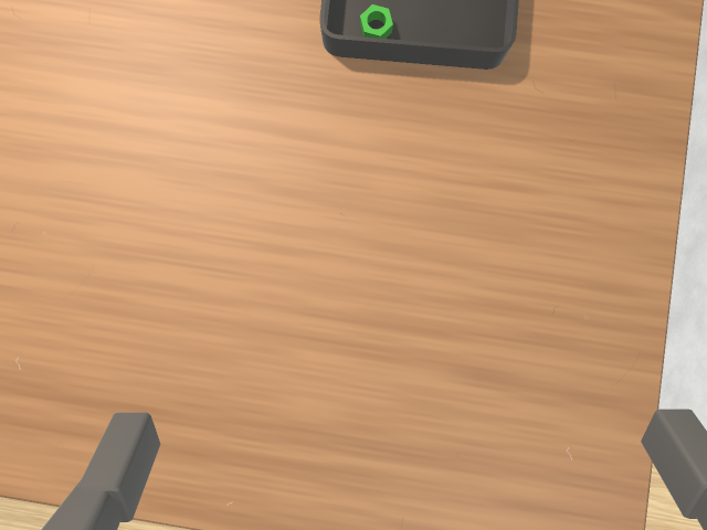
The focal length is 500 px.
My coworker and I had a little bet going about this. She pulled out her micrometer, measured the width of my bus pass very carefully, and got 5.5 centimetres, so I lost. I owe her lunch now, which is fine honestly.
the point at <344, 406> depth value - 27 centimetres
